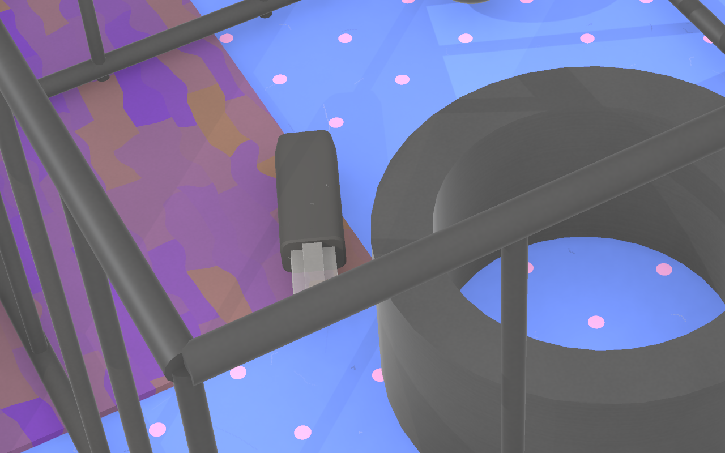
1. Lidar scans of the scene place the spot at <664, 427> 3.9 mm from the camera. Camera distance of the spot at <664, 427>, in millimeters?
About 374 mm, going by the photo. Is 3.9 mm a typo?
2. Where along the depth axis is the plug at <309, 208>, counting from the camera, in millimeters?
roughly 457 mm
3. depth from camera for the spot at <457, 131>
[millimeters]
roughly 423 mm
